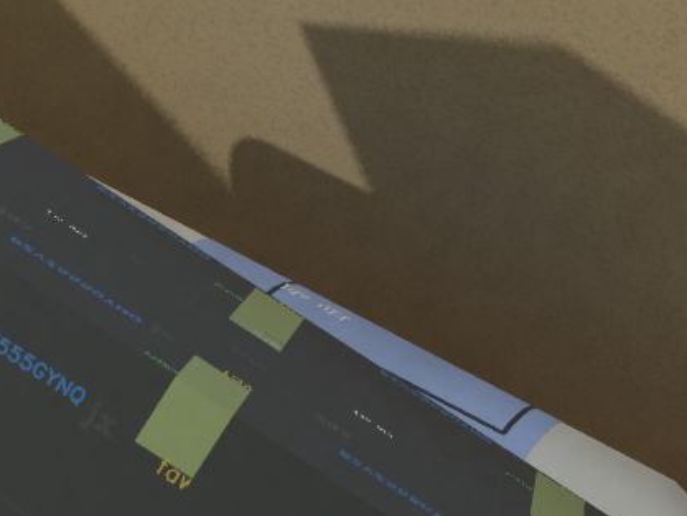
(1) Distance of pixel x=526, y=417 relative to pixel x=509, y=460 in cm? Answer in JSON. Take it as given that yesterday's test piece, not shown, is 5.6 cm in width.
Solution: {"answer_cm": 3.6}
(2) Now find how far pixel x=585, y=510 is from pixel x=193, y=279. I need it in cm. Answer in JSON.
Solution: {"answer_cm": 7.5}
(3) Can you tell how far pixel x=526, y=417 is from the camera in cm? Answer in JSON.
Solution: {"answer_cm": 41.7}
